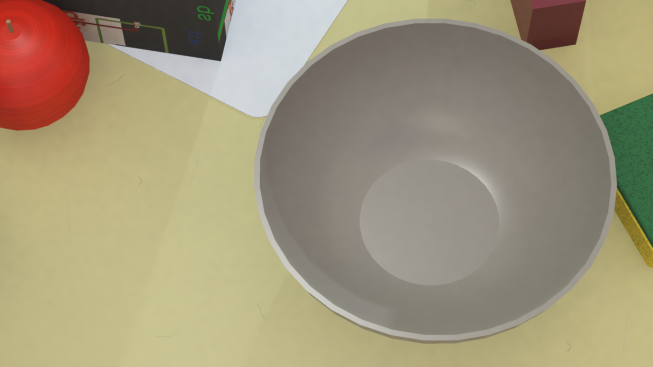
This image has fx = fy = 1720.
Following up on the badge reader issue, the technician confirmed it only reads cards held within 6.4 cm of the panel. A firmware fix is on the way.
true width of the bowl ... 19 cm.
